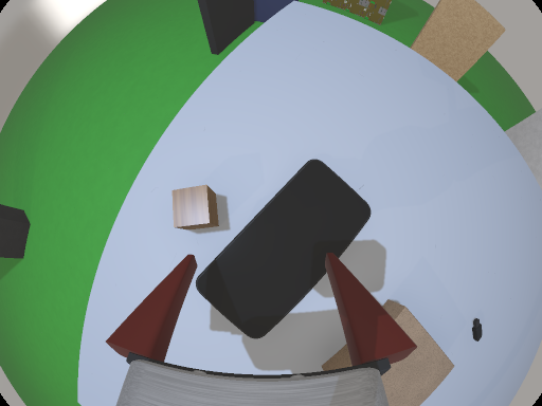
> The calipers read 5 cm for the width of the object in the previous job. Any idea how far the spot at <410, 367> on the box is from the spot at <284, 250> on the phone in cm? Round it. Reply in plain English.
About 17 cm.
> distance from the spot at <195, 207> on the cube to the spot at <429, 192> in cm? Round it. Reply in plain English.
Roughly 23 cm in a straight line.
